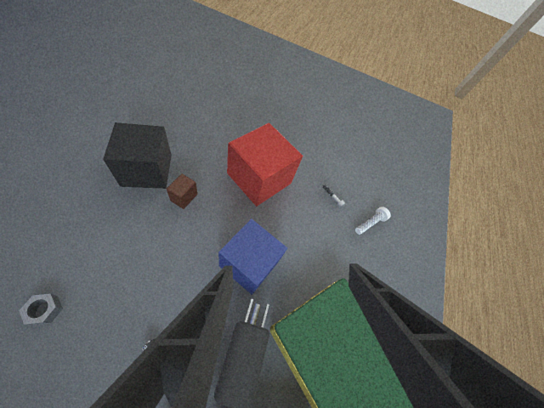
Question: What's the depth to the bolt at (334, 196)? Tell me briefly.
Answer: The depth of the bolt at (334, 196) is 11 in.

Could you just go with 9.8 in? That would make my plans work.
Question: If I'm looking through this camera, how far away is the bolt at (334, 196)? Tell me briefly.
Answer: The bolt at (334, 196) sits 11 in from the camera.

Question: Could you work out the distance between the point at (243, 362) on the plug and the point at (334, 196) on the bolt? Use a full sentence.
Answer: A string stretched from the point at (243, 362) on the plug to the point at (334, 196) on the bolt would measure 7.1 in.

